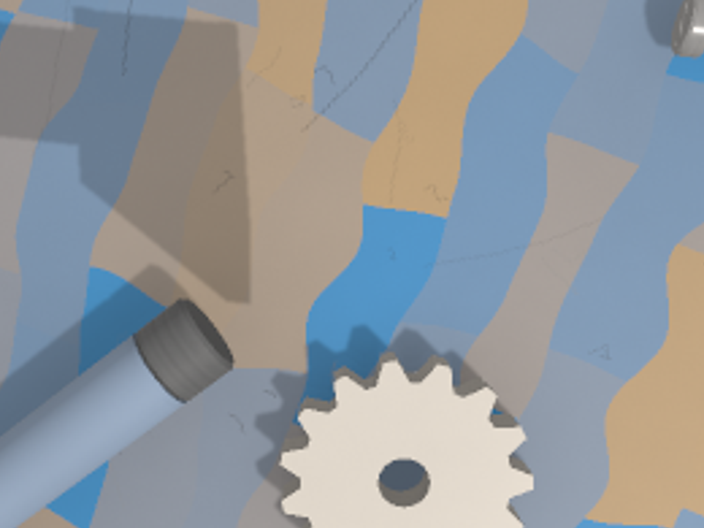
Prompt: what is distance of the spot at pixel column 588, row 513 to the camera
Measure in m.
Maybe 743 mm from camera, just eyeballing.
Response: approx. 0.222 metres

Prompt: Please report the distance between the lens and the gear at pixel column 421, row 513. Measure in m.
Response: approx. 0.21 metres

